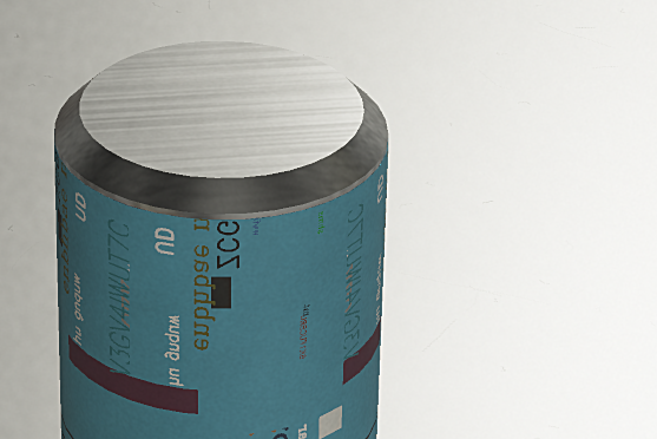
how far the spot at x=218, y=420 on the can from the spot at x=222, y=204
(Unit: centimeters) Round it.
about 4 centimeters
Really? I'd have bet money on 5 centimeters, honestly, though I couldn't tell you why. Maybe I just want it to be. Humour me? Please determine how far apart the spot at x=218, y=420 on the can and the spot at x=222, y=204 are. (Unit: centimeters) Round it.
about 4 centimeters
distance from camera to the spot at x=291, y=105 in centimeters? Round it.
about 50 centimeters
